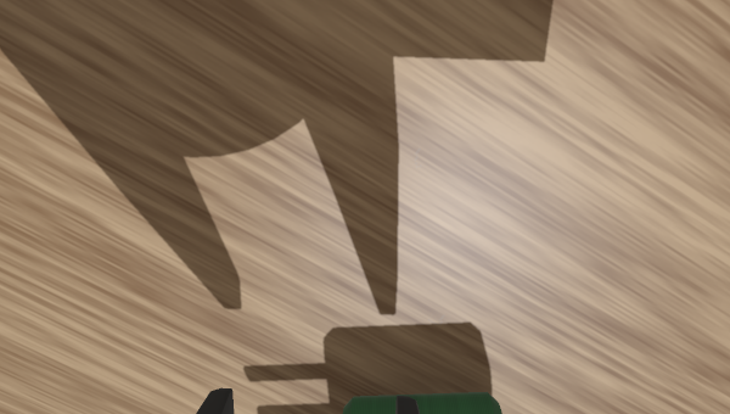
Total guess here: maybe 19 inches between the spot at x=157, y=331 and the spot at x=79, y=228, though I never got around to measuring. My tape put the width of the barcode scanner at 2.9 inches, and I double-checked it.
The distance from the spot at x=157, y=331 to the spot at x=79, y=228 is 1 inch.
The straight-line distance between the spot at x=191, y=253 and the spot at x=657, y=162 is 3.4 inches.
